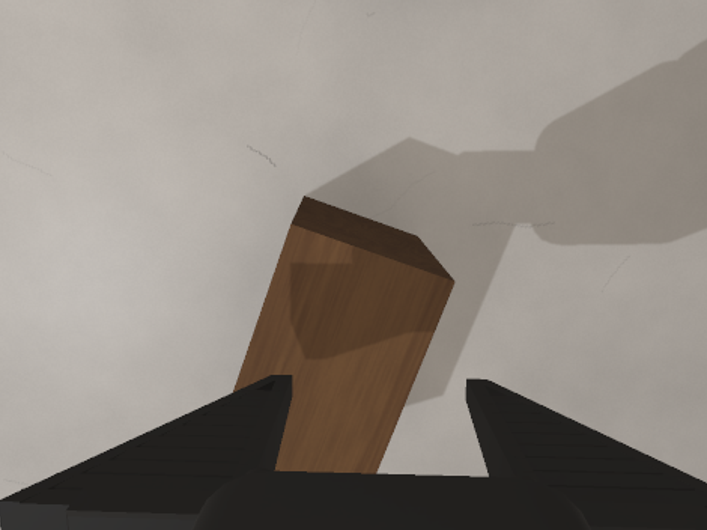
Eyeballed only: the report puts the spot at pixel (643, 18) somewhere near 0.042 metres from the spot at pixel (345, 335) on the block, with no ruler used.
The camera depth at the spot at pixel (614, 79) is 0.199 metres.
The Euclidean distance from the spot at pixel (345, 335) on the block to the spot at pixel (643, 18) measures 0.154 metres.
